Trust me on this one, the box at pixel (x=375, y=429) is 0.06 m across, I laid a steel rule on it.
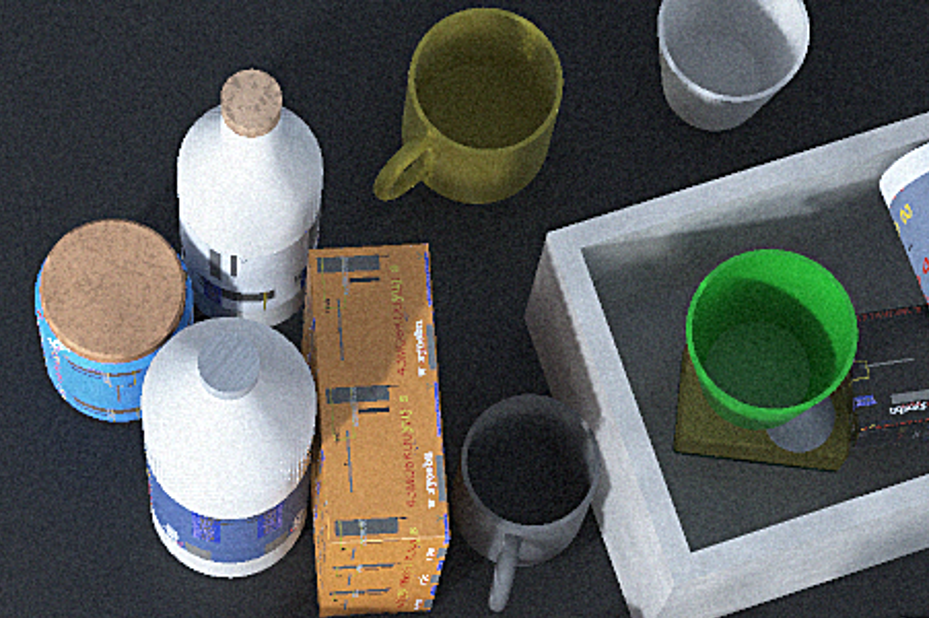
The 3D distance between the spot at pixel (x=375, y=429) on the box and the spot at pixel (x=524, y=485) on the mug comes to 0.2 m.
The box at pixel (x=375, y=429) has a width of 0.06 m.
